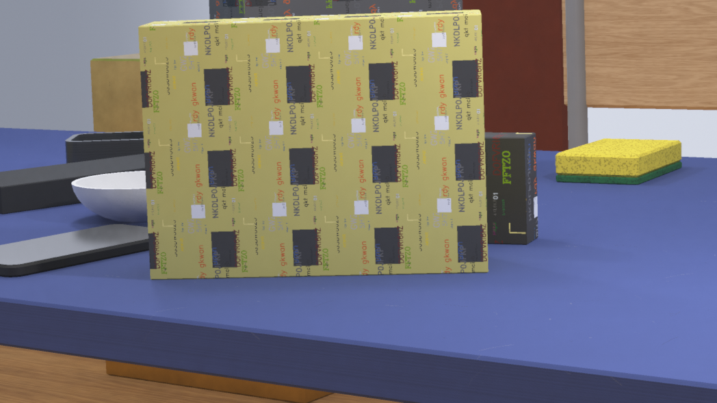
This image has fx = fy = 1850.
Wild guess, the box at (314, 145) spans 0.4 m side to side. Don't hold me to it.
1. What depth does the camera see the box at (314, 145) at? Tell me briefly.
About 1.145 m.
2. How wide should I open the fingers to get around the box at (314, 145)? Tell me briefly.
I'd say 0.211 m.
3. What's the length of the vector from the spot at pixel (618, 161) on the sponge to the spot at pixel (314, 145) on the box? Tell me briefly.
approx 0.439 m
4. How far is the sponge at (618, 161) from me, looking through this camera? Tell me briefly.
That's 1.501 m.
